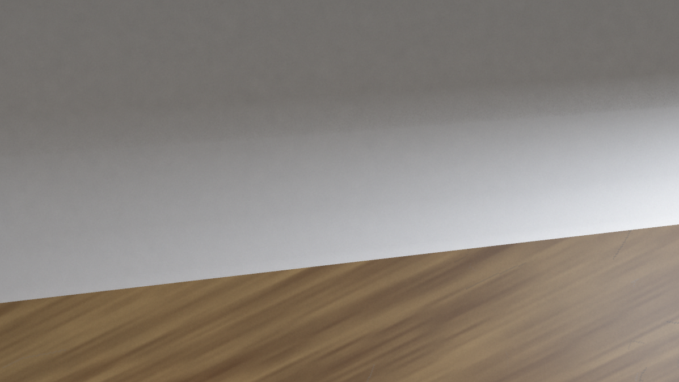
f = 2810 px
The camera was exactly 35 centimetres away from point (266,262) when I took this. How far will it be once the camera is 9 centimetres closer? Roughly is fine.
26 centimetres
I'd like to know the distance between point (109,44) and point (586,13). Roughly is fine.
around 8 centimetres
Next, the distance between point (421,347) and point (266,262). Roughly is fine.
around 47 centimetres
